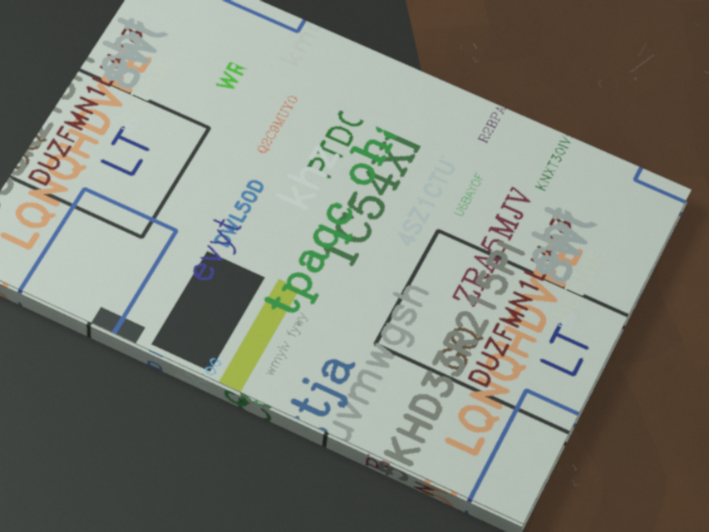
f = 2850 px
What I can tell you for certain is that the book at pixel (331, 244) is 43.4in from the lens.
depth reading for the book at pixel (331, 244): 43.4in.
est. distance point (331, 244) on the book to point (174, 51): 4.2in.
